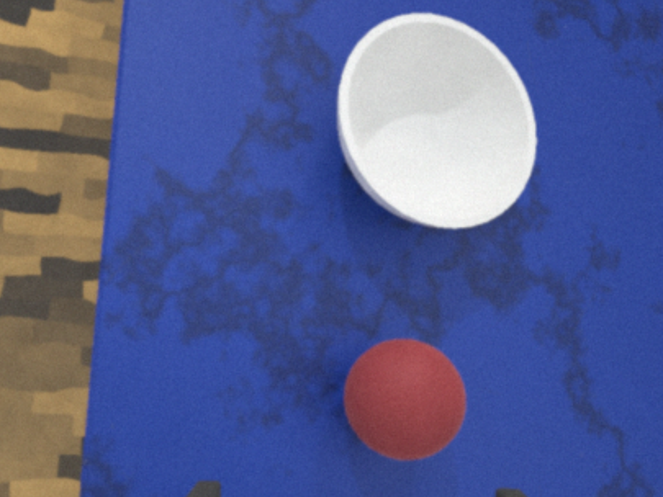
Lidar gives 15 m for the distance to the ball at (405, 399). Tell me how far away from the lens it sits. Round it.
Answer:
About 15 cm, going by the photo. Is 15 m a typo?
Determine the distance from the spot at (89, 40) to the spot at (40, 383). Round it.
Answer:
About 70 cm.
